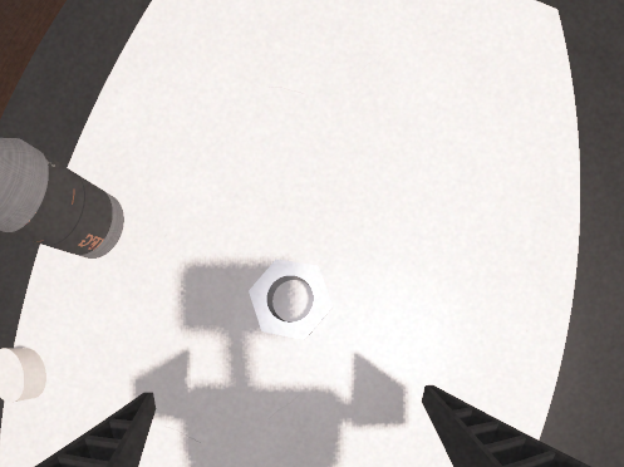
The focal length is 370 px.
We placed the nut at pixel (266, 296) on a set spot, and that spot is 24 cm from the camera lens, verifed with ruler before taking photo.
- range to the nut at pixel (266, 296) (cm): 24
